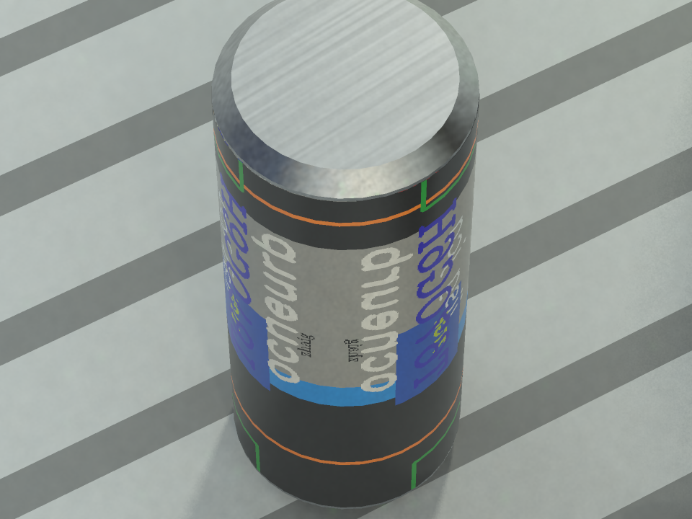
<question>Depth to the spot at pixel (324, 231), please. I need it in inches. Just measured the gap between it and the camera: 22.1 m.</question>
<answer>Roughly 22.1 inches. The 22.1 m figure must have the wrong number or unit.</answer>
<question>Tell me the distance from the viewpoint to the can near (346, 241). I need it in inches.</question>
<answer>22.2 inches</answer>
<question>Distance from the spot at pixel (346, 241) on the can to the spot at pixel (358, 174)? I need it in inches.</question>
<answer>0.7 inches</answer>
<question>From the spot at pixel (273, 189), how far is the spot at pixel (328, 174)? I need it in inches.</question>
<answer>0.5 inches</answer>
